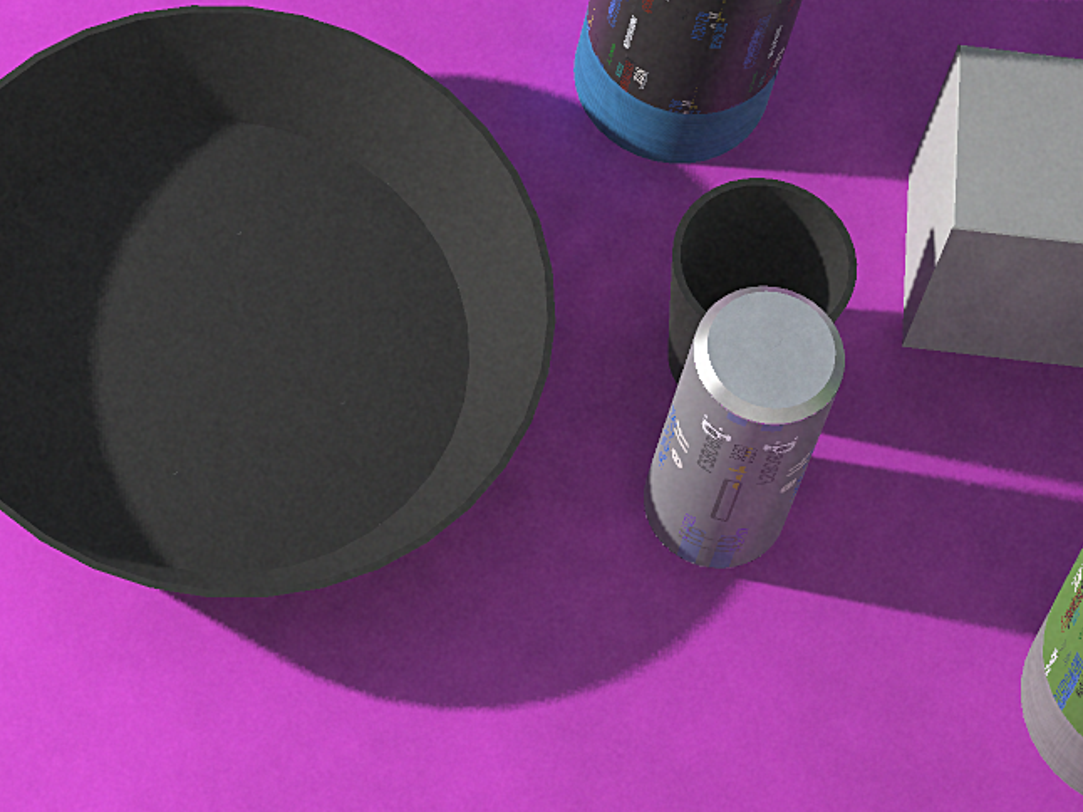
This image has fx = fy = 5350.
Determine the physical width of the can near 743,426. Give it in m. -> 0.05 m.
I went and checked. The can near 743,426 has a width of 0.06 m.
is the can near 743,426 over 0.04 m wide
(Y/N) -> Y.
